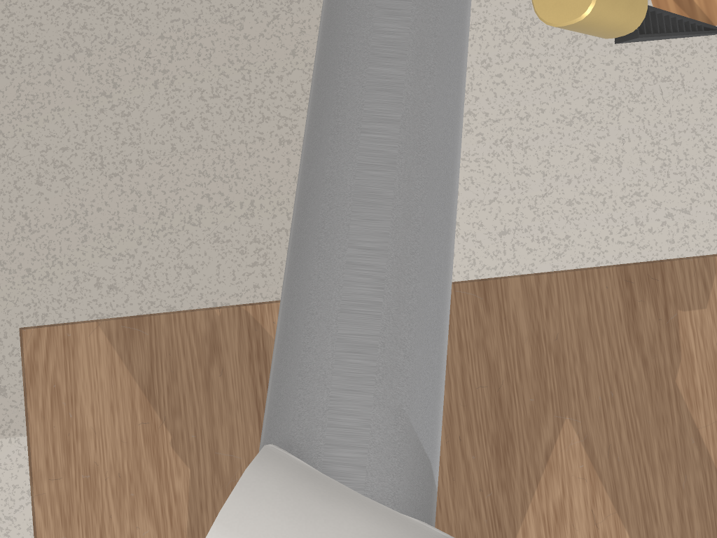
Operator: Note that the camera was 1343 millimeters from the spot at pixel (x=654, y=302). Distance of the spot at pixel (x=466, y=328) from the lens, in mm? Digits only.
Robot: 1338
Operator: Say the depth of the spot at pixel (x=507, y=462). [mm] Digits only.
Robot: 1315
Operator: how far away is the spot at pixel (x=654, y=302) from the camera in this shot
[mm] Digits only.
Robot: 1343
